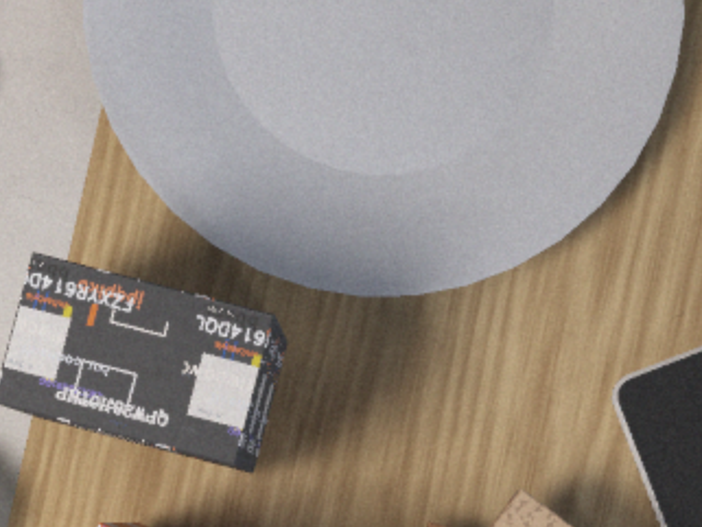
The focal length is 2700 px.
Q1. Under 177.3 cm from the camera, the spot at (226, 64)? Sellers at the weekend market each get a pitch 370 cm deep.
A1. Yes

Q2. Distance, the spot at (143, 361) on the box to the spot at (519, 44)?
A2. 26.3 cm

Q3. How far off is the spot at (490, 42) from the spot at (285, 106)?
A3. 9.5 cm

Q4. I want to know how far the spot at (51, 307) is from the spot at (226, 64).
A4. 20.3 cm

